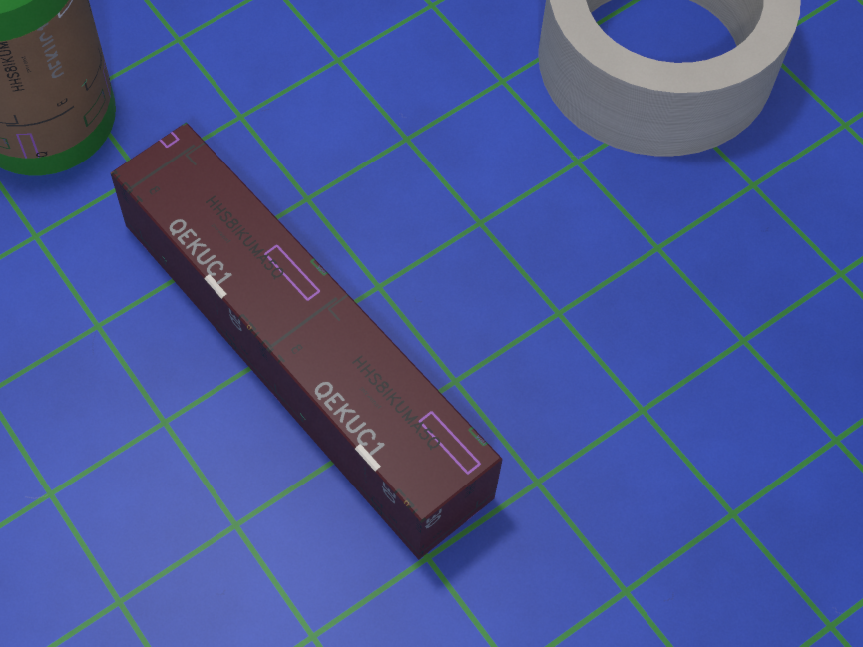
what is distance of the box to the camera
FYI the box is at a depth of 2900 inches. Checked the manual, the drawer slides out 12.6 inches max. It looks closer to 22.7 inches, so I'd double-check that 2900 inches.
